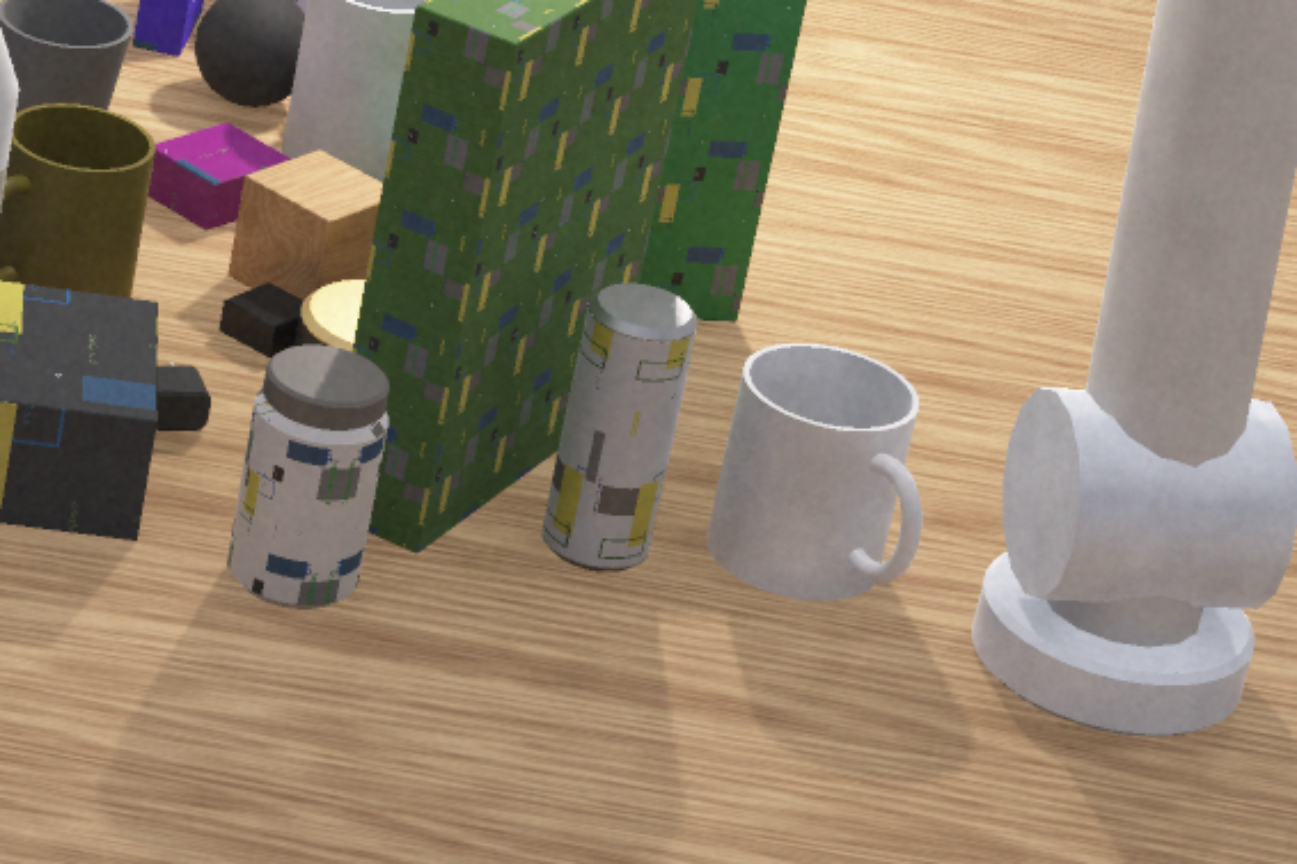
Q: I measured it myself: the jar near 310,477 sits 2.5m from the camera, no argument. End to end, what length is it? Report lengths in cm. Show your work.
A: Depth = 250.0 cm (given)
Edges: (284, 607), (334, 348)
Span in pixels = sqrt((334 - 284)**2 + (607 - 348)**2) = 264 px
Focal length ~ 5450 px
True span = depth * span in pixels / focal length = 250.0 * 264 / 5450 = 12.1 cm
